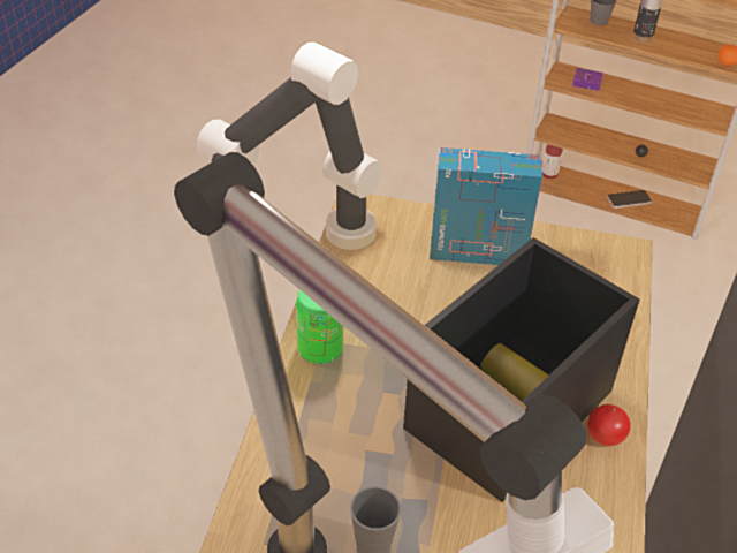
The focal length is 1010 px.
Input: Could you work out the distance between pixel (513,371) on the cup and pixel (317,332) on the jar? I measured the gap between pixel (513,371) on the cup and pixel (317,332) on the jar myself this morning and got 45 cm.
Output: 45 cm
